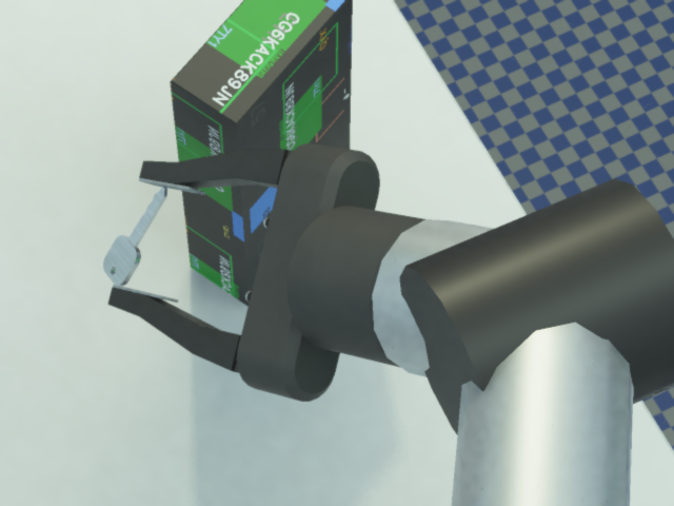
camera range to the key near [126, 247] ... 1.15 m
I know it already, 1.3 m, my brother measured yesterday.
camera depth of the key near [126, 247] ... 1.3 m
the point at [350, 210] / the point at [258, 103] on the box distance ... 0.13 m
